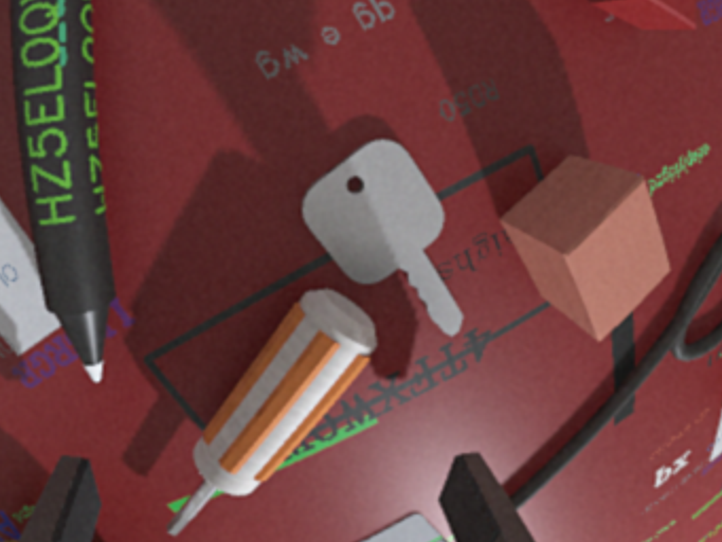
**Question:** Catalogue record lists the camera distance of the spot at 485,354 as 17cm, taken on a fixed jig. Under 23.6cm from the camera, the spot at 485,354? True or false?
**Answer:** true

